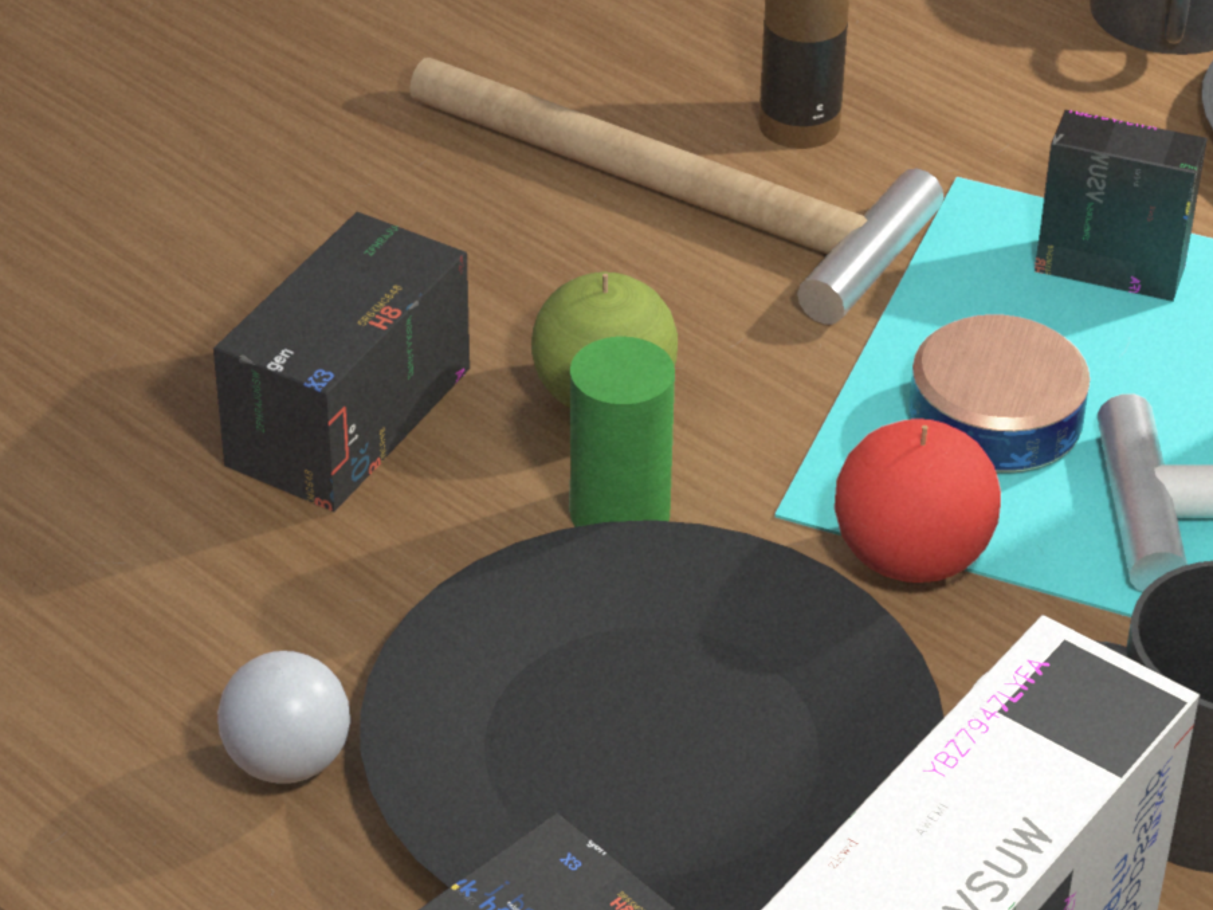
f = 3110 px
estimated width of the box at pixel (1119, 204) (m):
0.07
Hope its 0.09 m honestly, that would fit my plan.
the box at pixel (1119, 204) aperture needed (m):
0.07
